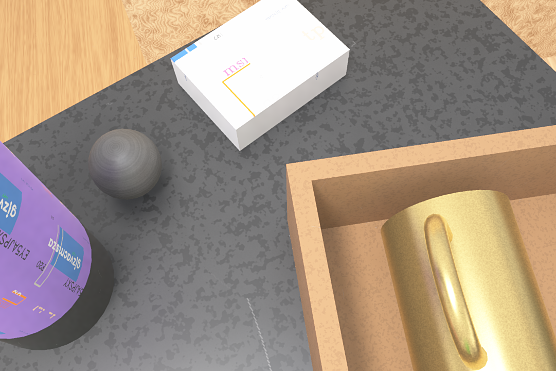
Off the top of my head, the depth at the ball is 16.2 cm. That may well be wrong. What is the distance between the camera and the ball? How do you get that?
True size ≈ 4.2 cm
Edges: (88, 164), (161, 164)
Size in pixels = 161 − 88 = 73 px
Focal length ≈ 540 px
Distance from the camera = focal length × true size ÷ size in pixels = 540 × 4.2 ÷ 73 = 31.1 cm
